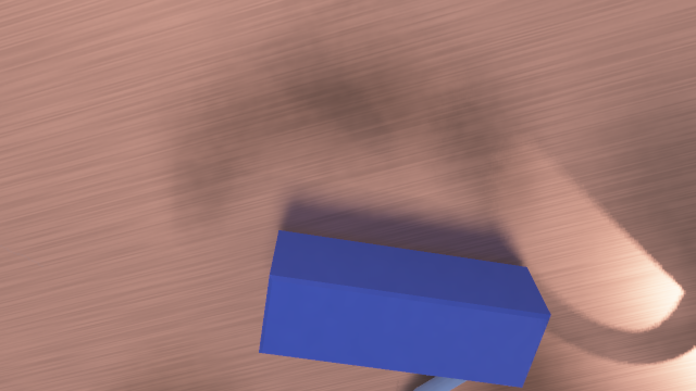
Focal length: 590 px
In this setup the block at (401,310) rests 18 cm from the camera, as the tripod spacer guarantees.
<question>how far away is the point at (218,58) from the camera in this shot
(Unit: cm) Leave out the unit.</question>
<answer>17.6</answer>
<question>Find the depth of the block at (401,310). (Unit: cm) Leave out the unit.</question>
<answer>18</answer>
